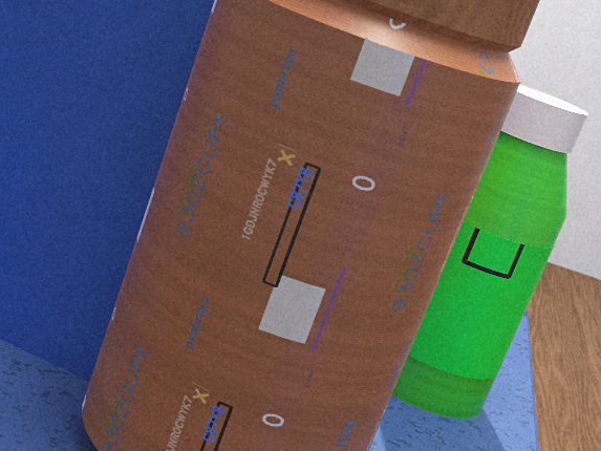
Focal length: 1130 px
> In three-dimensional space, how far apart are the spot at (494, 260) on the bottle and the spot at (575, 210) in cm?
They're about 309.8cm apart.
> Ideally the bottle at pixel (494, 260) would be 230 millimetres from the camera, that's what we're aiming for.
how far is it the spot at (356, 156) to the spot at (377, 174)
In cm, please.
Approximately 0.6cm.
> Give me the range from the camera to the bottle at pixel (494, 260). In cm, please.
Looks like 35.4cm.
